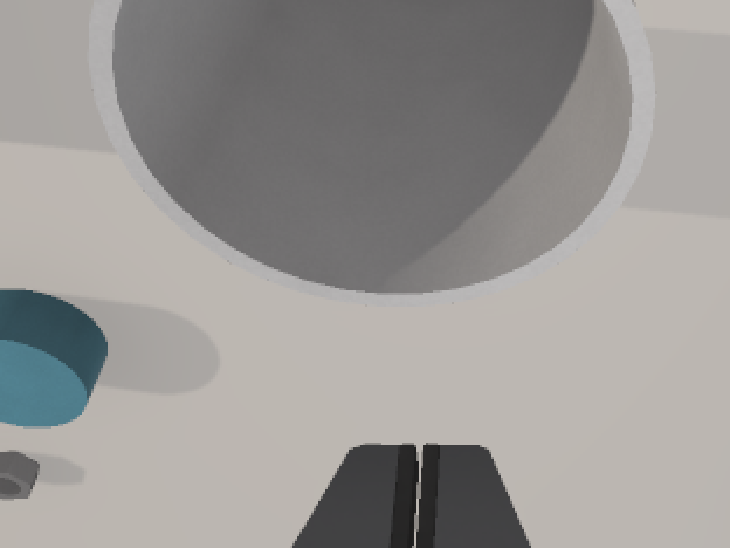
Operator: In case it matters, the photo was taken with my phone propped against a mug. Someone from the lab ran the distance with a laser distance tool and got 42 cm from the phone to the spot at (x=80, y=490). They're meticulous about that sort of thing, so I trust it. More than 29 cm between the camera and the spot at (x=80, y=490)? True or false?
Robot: True
